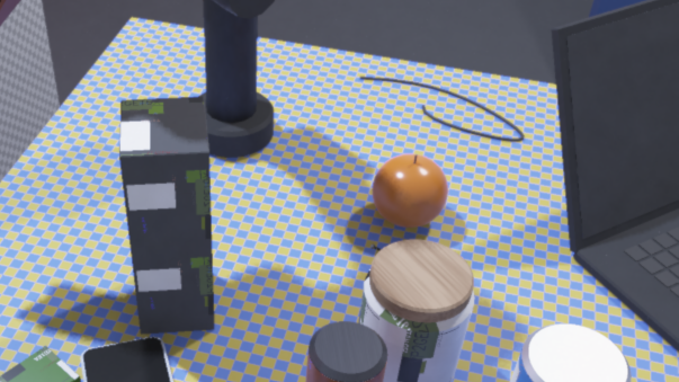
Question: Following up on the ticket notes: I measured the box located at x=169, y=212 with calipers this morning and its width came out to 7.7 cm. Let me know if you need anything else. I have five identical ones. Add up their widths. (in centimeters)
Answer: 38.5 cm

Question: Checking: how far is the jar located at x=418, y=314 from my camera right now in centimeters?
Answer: around 75.4 cm

